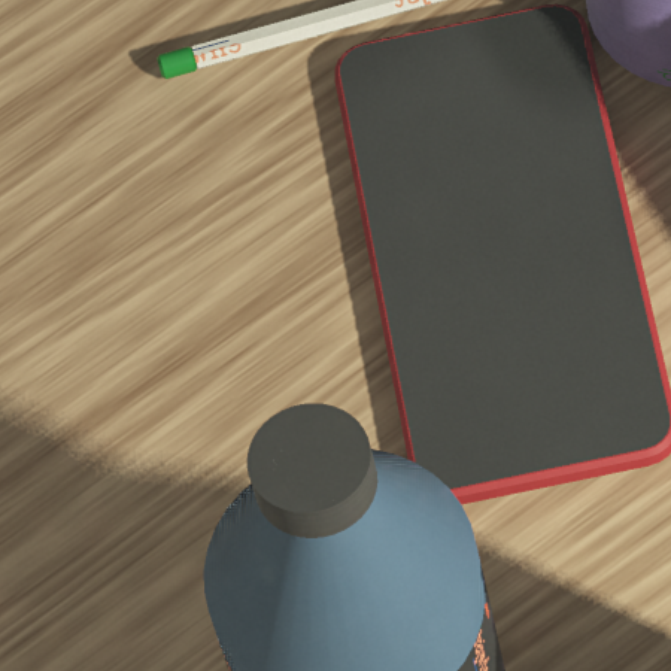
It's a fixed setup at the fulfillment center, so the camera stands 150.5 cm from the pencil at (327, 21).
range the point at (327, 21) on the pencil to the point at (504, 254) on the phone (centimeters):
11.1
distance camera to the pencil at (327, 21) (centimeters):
150.5
